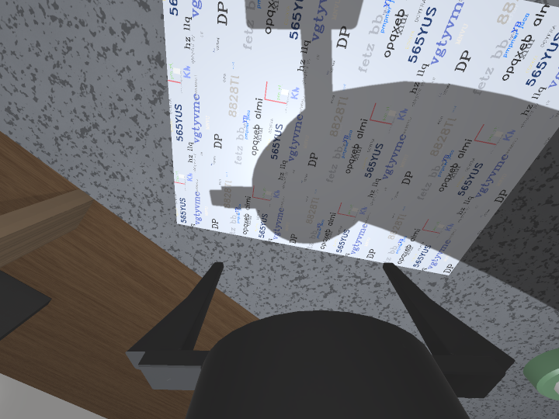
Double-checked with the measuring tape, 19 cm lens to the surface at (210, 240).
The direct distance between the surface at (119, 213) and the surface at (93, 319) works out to 209.1 cm.
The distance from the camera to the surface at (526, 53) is 11.4 cm.
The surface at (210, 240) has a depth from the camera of 19 cm.
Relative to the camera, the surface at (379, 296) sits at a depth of 20.5 cm.
